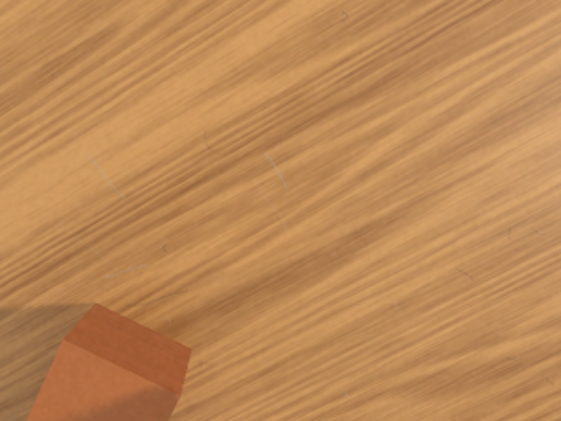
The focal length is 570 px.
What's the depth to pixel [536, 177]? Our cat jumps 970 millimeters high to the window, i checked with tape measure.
141 millimeters
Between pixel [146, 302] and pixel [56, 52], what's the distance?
63 millimeters
